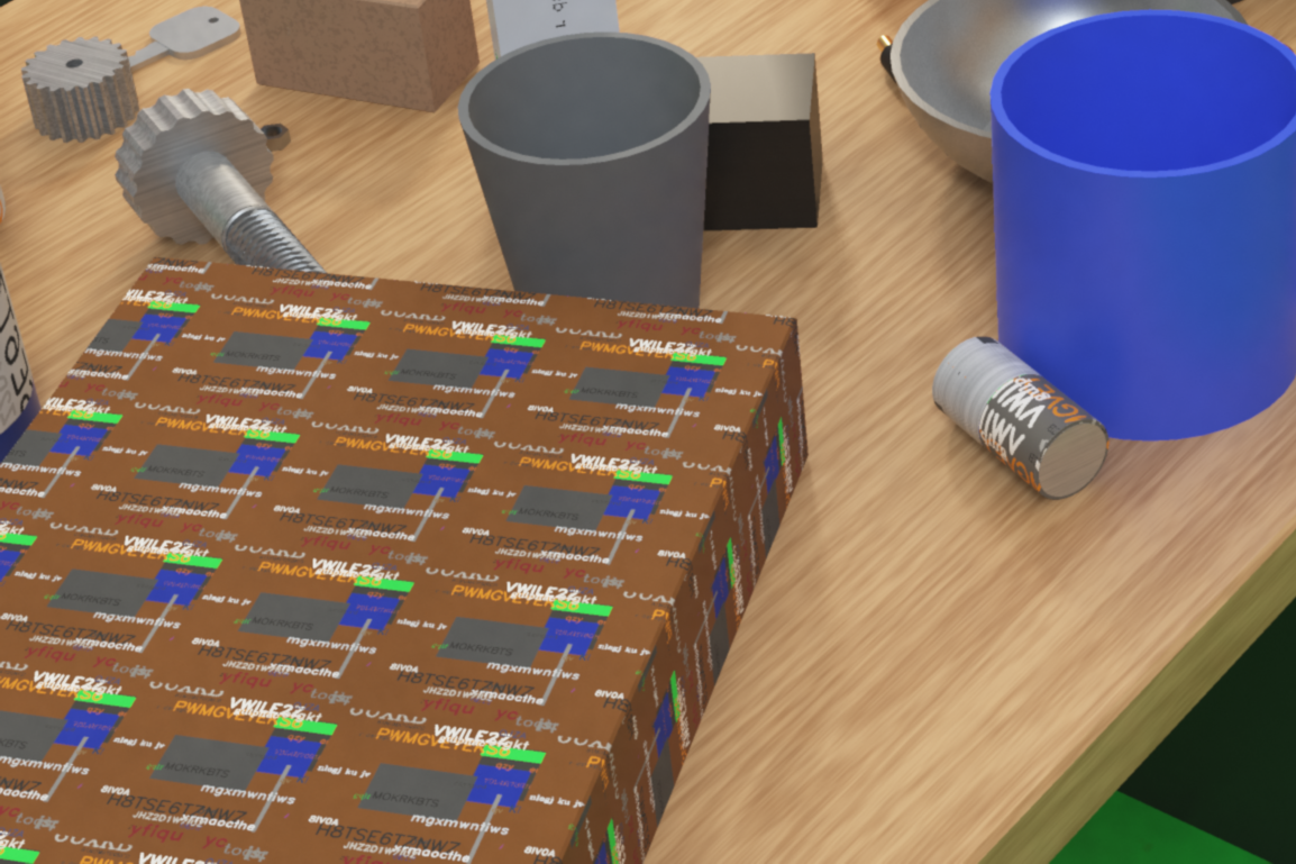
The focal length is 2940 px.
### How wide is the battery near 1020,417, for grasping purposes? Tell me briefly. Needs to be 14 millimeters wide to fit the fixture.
Measured across, the battery near 1020,417 comes to 25 millimeters.

